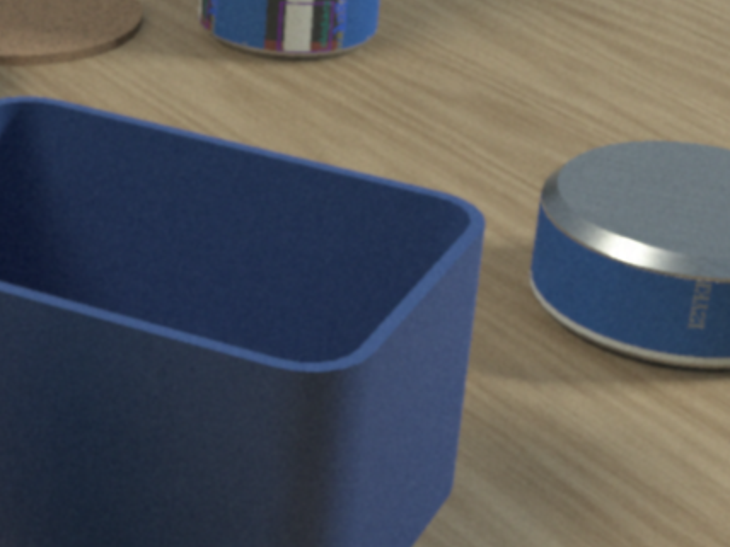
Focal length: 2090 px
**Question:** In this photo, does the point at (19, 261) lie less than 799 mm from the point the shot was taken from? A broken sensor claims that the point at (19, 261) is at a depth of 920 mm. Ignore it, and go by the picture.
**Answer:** Yes

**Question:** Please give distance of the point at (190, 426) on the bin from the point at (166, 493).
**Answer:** Approximately 19 mm

